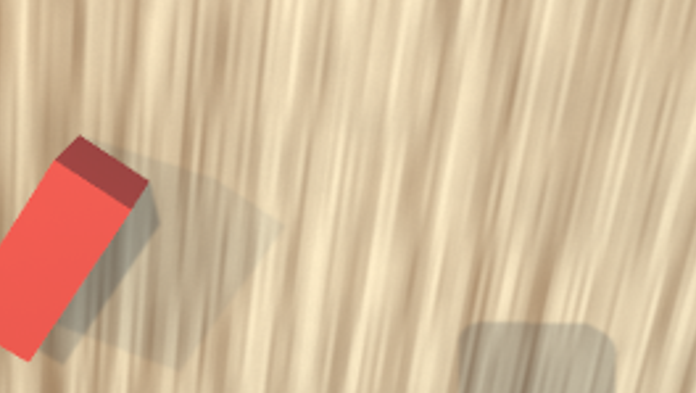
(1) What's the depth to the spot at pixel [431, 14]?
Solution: roughly 29.7 cm
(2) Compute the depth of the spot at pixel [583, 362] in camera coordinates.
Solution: roughly 32.6 cm
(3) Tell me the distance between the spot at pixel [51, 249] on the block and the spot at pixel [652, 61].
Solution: roughly 17 cm
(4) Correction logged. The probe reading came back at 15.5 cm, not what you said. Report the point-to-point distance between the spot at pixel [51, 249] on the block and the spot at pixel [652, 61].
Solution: 15.5 cm
